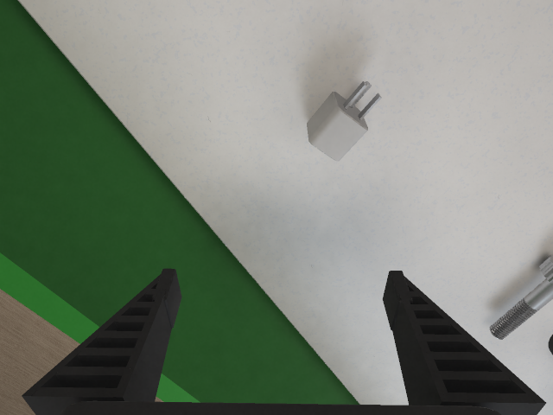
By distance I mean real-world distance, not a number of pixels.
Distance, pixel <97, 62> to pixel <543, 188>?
About 342 mm.
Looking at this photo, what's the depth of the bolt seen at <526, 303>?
About 354 mm.
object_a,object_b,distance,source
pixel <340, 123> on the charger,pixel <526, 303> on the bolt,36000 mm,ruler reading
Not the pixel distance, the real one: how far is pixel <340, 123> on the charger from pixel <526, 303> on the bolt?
Roughly 267 mm. The 36000 mm figure must have the wrong number or unit.
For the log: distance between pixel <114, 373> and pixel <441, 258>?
About 309 mm.
